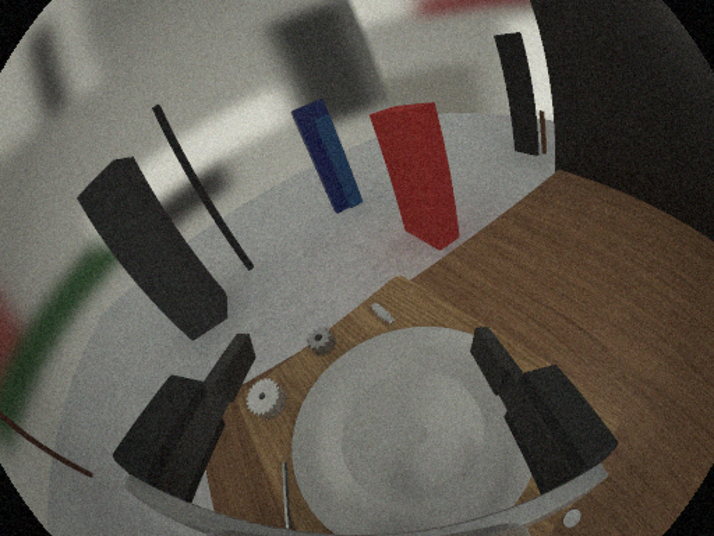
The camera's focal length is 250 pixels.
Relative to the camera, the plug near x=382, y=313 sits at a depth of 34.7 cm.
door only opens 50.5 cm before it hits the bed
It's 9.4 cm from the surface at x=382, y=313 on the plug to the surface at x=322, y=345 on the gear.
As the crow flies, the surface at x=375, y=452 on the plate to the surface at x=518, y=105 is 291 cm.
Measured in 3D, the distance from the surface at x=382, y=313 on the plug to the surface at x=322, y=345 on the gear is 9.4 cm.
